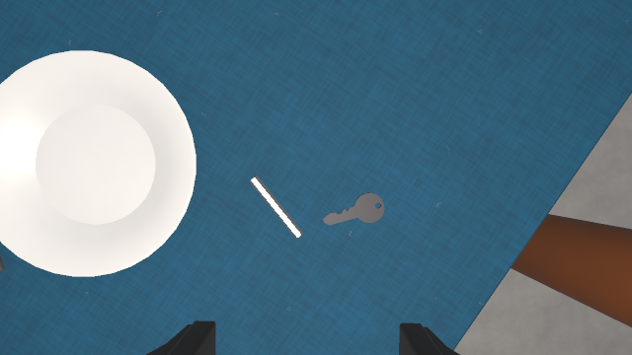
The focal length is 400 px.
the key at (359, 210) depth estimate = 29 centimetres
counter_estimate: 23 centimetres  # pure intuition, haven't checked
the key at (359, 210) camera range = 29 centimetres
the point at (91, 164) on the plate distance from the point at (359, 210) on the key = 19 centimetres
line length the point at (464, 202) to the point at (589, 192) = 92 centimetres
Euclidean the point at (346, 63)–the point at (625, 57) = 20 centimetres
